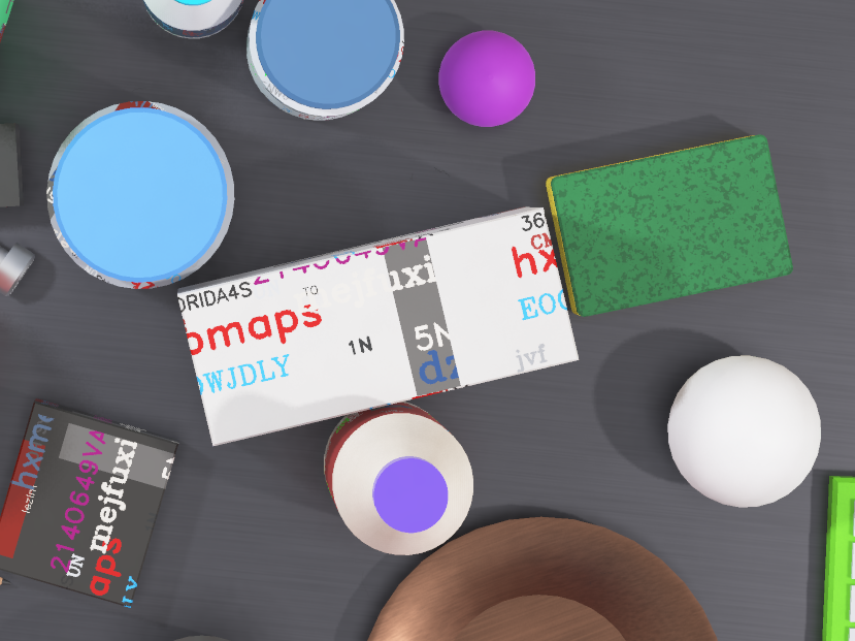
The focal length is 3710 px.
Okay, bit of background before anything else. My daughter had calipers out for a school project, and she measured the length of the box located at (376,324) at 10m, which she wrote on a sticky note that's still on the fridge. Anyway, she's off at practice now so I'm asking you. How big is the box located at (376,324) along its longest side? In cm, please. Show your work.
10m can't be right, so I'll go by the picture.
Depth: about 156.8 cm
Endpoints: (195, 367), (560, 281)
Span in the image = sqrt((560 - 195)^2 + (367 - 281)^2) = 375 px
Actual span = depth * span in the image / focal length = 156.8 * 375 / 3710 = 15.8 cm
